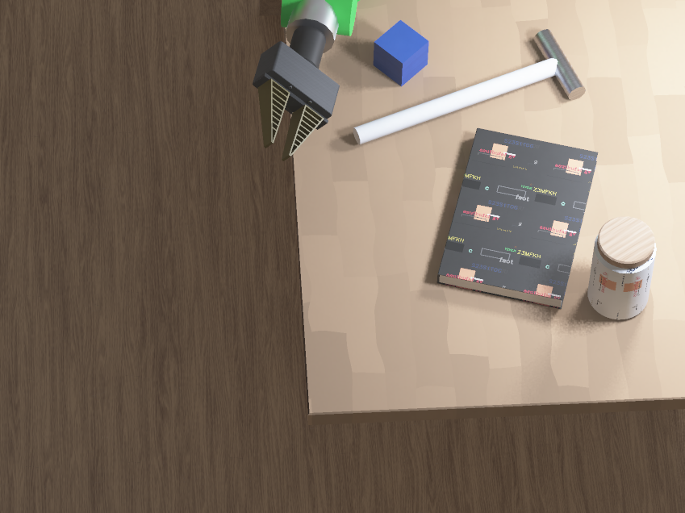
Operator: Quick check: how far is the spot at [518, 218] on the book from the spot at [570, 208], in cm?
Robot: 7 centimetres
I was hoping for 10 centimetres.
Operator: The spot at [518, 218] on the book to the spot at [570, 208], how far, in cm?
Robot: 7 centimetres
